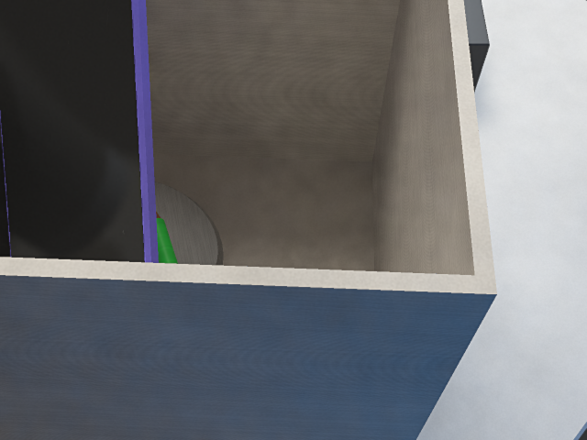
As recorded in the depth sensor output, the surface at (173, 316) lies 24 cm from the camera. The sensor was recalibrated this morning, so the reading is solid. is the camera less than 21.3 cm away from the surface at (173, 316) no
